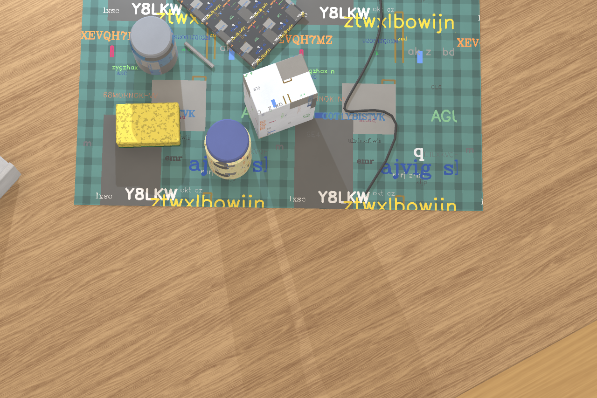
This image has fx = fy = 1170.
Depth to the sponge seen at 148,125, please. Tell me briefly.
The camera is separated from the sponge seen at 148,125 by 1.83 m.

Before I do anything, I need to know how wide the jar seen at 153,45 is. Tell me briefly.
Measured across, the jar seen at 153,45 comes to 0.07 m.

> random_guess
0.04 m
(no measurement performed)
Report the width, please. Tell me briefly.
For the jar seen at 153,45, the width is 0.07 m.

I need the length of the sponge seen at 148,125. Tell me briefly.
Along its longest axis, the sponge seen at 148,125 measures 0.1 m.

